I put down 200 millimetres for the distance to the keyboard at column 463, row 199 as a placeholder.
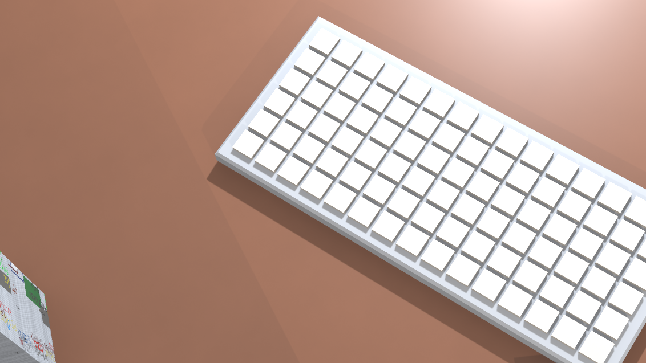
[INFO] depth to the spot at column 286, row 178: 742 millimetres
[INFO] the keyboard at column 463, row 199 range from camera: 726 millimetres
